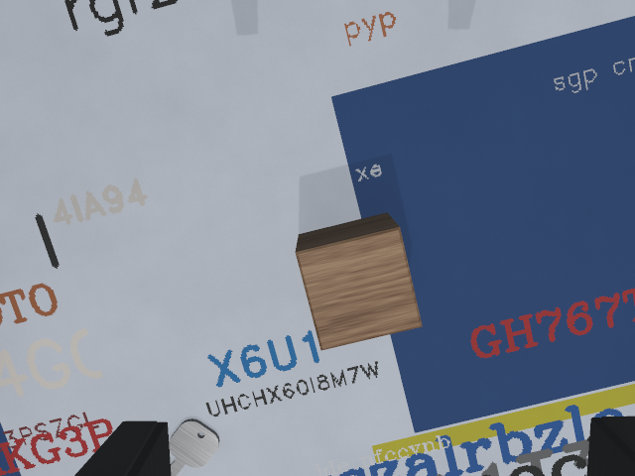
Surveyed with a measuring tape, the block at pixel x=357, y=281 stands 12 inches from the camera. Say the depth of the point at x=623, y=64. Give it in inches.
That's 13.4 inches.
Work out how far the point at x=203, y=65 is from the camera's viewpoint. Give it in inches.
That's 13.4 inches.
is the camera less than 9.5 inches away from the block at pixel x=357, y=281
Nope
